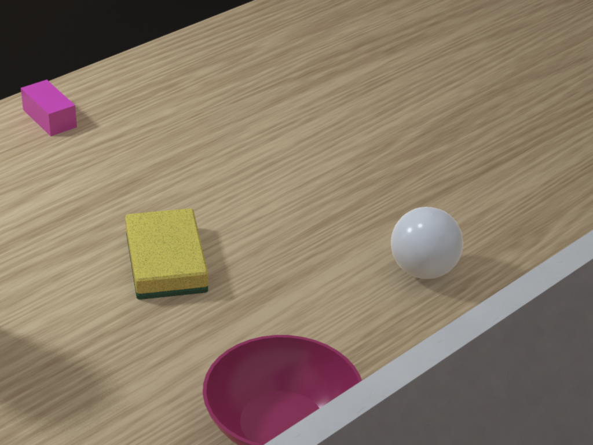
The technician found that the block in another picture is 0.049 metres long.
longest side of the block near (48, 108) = 0.07 metres
